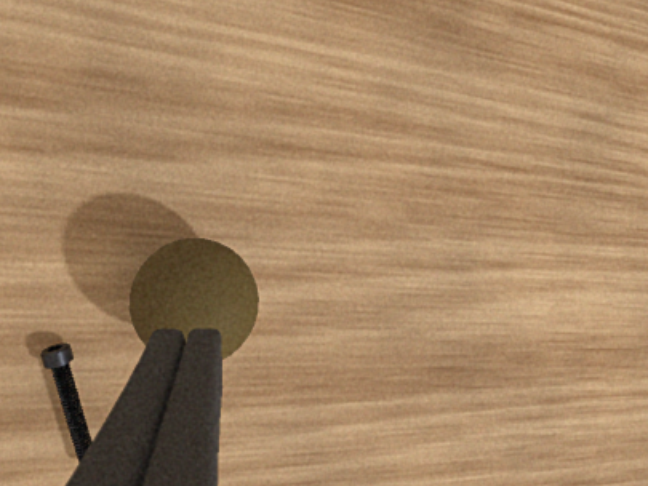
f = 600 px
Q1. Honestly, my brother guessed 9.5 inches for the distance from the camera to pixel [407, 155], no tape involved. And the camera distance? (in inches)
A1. Approximately 9.4 inches.

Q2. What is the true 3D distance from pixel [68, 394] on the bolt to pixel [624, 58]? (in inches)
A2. Approximately 10.7 inches.

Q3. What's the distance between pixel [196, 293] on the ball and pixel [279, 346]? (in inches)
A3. Approximately 2.5 inches.

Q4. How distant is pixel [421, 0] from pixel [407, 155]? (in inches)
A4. Approximately 2.3 inches.

